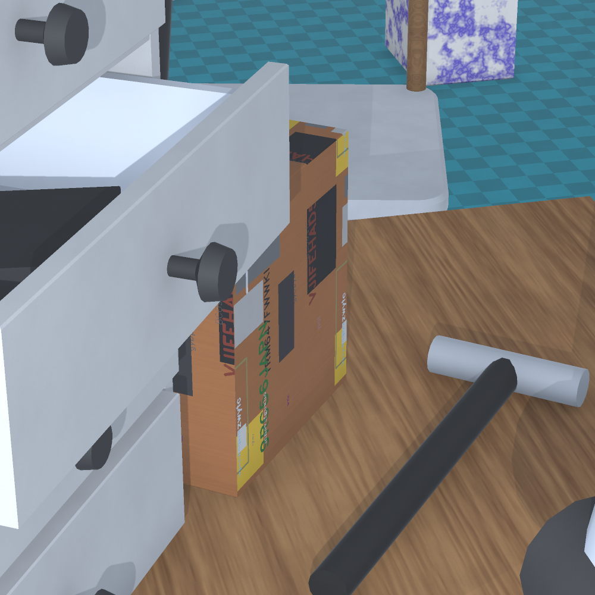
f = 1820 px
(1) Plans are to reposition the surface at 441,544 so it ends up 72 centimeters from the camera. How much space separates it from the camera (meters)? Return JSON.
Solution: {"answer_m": 1.105}
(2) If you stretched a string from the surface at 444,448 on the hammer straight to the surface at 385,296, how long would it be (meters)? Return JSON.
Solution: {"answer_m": 0.261}
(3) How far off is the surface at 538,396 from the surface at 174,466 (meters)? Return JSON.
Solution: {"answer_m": 0.301}
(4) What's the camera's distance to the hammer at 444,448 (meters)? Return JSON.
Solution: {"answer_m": 1.158}
